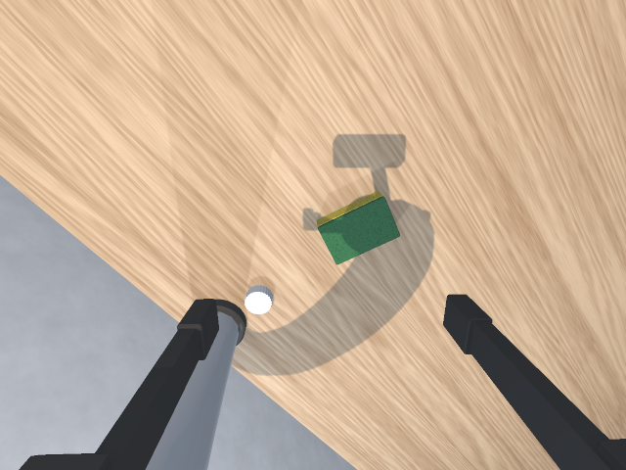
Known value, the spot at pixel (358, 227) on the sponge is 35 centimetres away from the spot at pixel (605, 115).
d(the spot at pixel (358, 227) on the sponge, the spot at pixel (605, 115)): 35 centimetres
